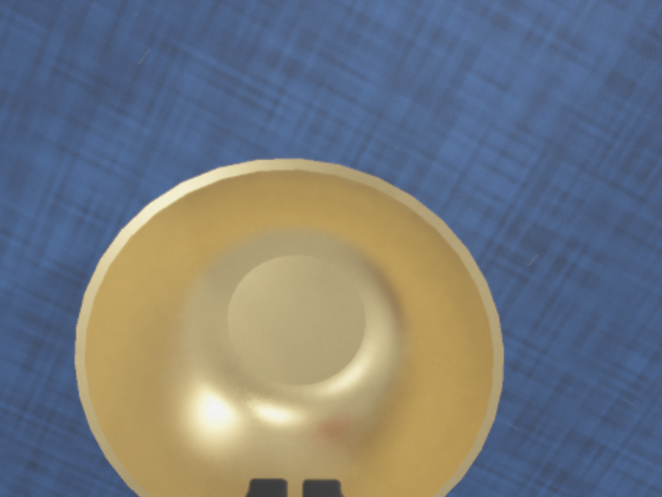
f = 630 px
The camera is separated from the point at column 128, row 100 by 8.7 in.
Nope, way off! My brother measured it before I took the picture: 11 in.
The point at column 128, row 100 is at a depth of 11 in.
